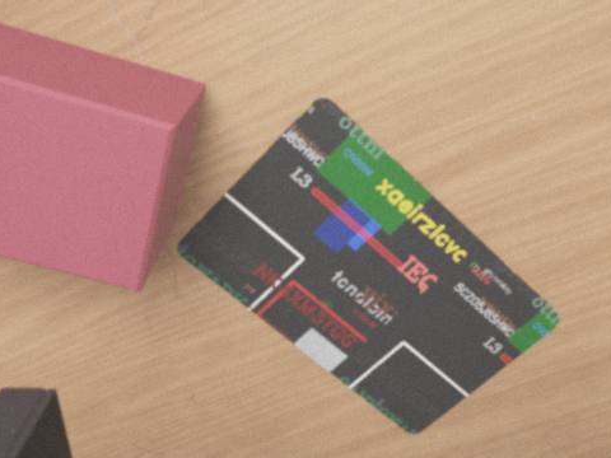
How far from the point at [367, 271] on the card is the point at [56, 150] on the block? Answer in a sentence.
The vector from the point at [56, 150] on the block to the point at [367, 271] on the card has a length of 79 mm.
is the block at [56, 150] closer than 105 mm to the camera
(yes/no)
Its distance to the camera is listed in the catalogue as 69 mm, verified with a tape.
Yes
